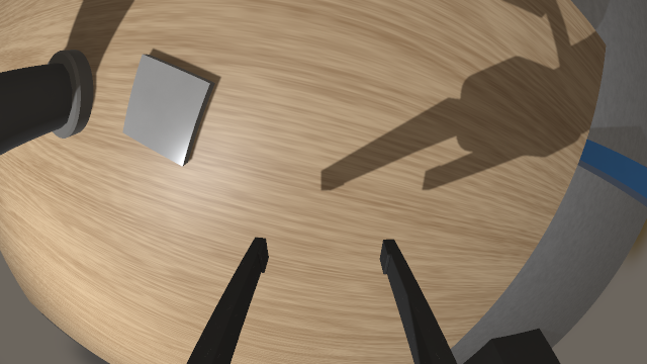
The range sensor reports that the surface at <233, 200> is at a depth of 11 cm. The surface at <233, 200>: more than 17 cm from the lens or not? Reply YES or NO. NO
